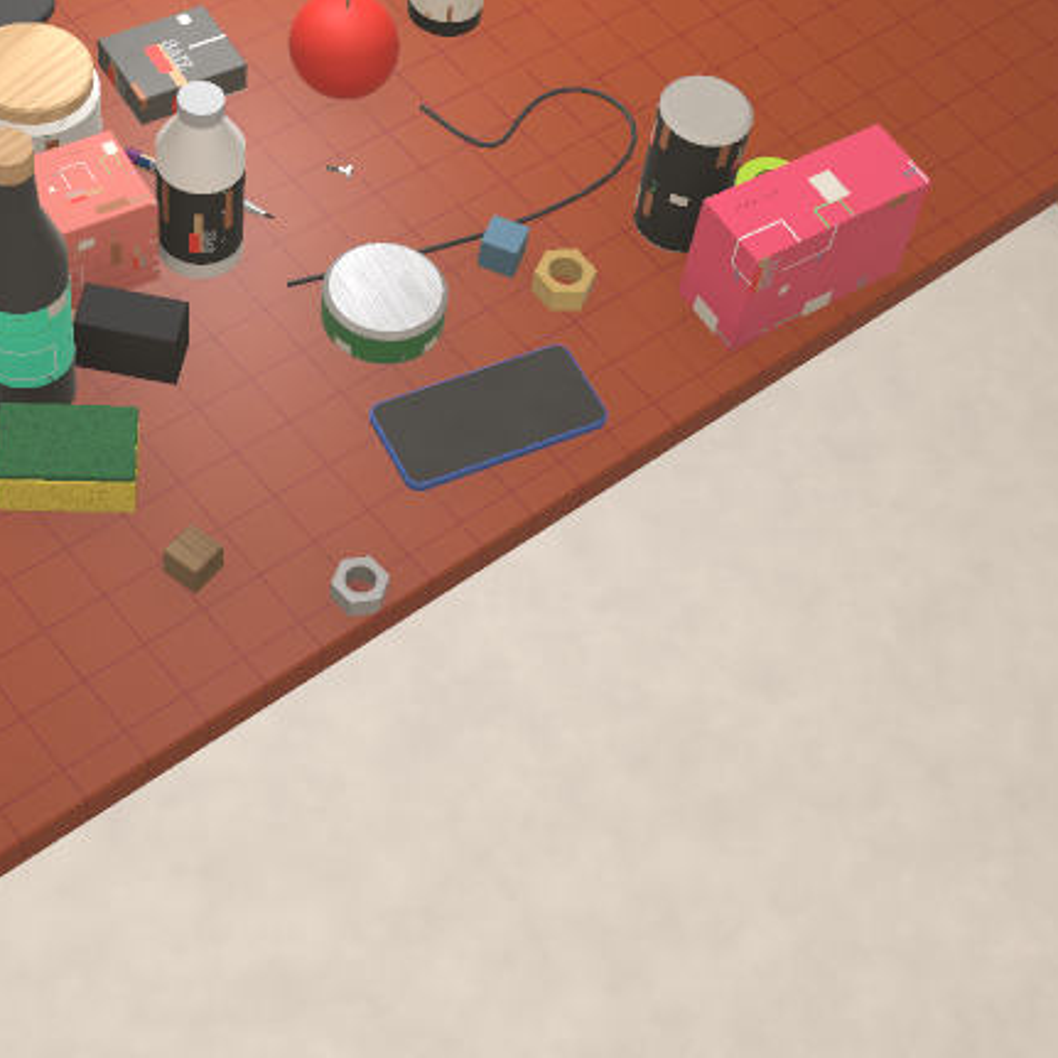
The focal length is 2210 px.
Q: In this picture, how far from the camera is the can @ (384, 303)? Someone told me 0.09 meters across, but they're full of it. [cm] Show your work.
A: Real span: about 8.2 cm
Opposite edges: (322, 303), (445, 303)
Apparent span = 445 - 322 = 123 px
Distance = focal length * real span / apparent span = 2210 * 8.2 / 123 = 147.3 cm
